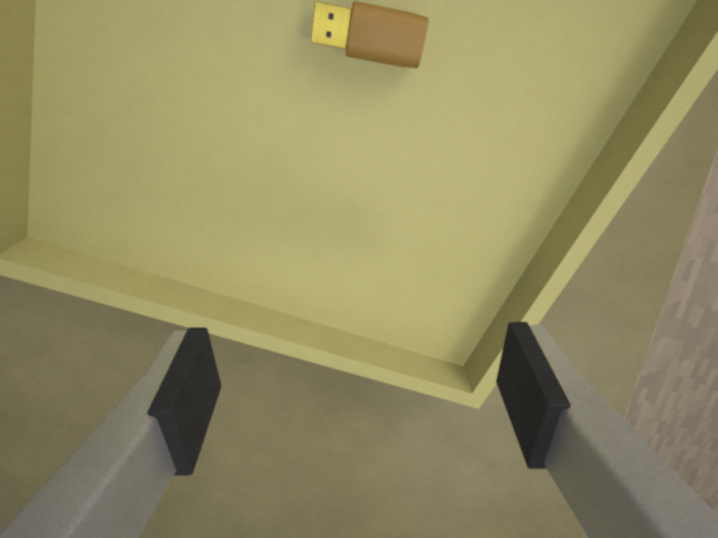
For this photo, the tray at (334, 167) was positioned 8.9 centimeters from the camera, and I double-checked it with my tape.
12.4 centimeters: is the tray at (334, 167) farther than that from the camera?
Nope

